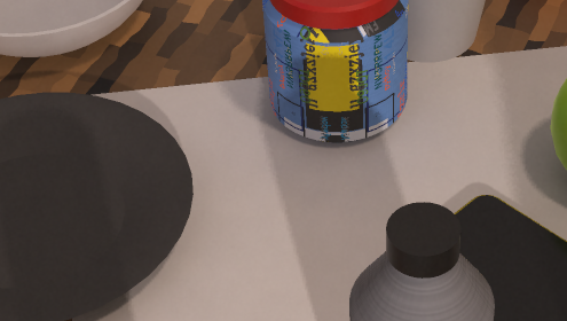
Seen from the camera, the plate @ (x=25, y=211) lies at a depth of 79 cm.
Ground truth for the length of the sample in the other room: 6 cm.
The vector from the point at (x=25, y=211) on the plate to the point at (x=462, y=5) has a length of 28 cm.
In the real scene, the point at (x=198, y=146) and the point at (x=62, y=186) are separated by 8 cm, point to point.
